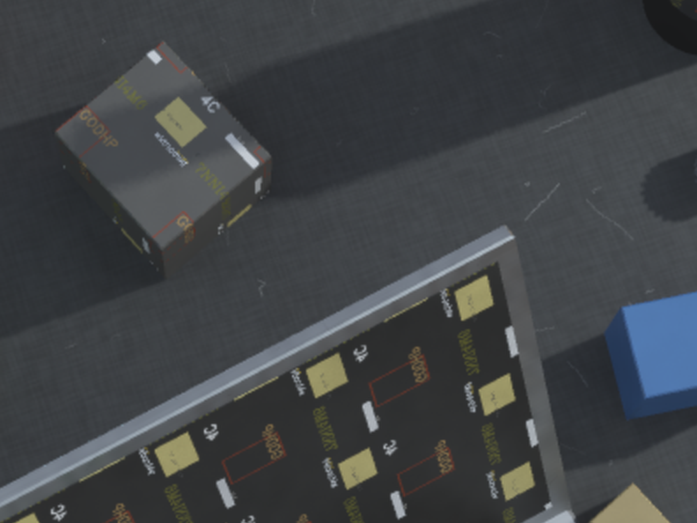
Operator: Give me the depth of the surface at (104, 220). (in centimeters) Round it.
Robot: 105 centimetres
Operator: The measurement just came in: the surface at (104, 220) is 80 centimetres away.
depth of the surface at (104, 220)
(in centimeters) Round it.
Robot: 80 centimetres
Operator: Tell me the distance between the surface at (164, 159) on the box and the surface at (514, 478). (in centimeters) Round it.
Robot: 16 centimetres
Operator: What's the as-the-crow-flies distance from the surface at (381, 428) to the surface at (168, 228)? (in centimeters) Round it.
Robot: 12 centimetres
